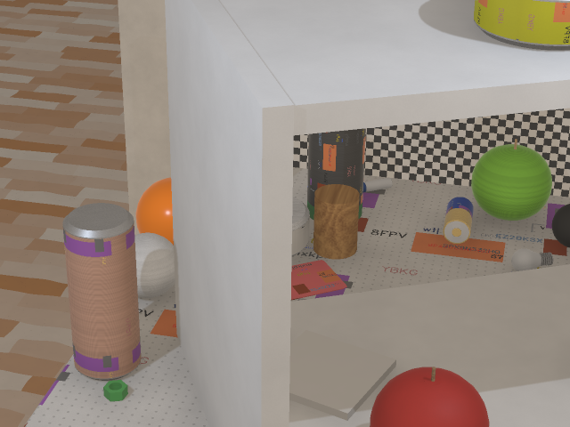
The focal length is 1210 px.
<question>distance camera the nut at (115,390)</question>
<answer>36.4in.</answer>
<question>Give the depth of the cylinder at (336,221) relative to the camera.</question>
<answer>43.6in.</answer>
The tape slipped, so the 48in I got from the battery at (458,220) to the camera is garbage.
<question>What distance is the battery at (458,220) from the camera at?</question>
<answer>45in.</answer>
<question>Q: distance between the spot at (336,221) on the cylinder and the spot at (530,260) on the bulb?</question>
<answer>7in.</answer>
